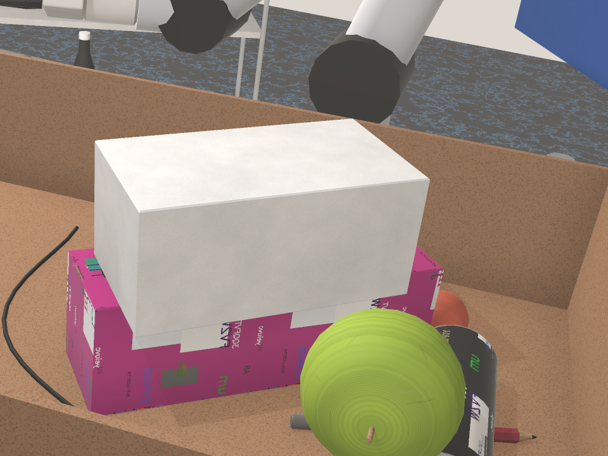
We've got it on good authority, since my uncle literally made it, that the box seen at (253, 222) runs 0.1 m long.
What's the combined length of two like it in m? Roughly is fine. That would be 0.2 m.
